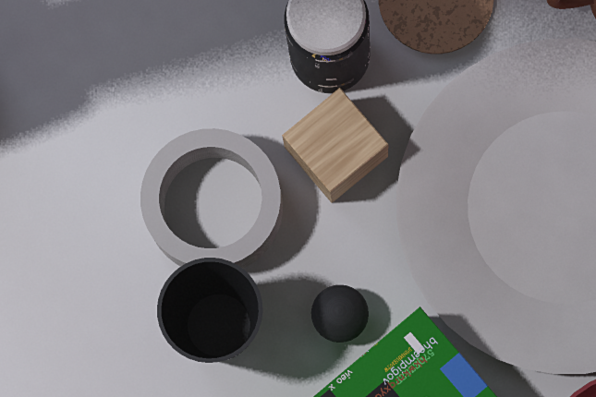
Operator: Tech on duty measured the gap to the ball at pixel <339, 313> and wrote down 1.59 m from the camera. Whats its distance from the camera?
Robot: 1.59 m
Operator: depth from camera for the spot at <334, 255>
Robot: about 1.63 m
